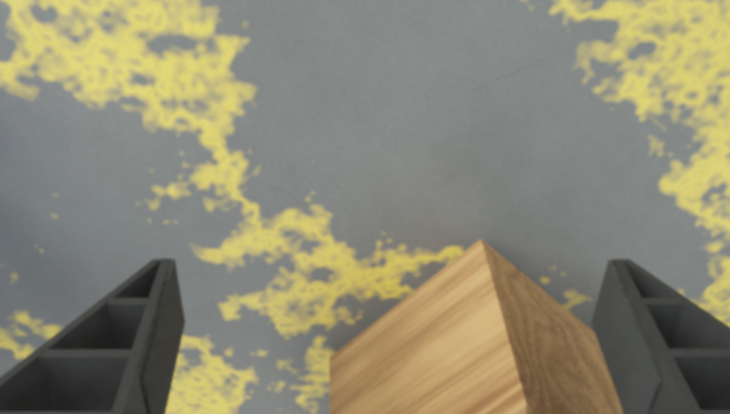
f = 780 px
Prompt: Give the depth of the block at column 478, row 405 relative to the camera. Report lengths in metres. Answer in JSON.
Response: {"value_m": 0.138}

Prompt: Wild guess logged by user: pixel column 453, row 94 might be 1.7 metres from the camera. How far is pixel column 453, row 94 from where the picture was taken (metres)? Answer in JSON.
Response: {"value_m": 0.149}

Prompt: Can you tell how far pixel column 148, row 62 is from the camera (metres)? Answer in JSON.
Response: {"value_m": 0.143}

